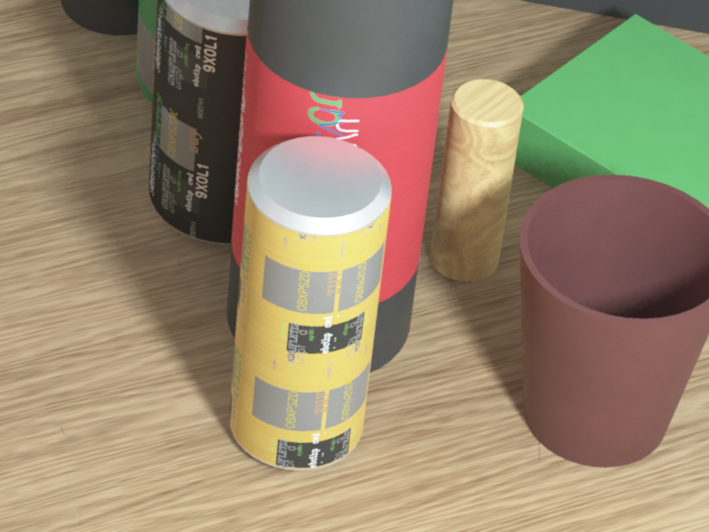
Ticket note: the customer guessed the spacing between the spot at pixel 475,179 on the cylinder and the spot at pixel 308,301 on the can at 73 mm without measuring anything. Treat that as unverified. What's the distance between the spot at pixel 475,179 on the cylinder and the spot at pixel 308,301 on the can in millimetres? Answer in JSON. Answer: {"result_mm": 139}
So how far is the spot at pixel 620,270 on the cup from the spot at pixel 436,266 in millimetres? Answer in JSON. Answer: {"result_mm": 94}
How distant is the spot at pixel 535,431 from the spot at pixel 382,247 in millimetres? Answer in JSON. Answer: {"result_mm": 127}
